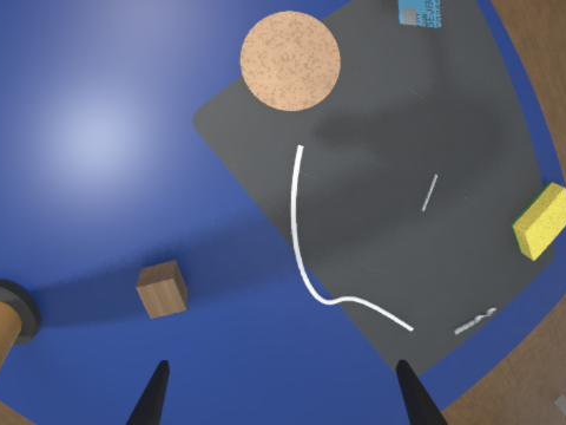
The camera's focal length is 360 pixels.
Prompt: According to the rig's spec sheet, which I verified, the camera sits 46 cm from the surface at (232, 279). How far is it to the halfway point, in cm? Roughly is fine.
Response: 23 cm

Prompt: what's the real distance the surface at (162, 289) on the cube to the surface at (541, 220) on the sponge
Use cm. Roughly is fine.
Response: about 57 cm

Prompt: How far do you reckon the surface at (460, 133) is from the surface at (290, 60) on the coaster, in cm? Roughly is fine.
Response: about 25 cm

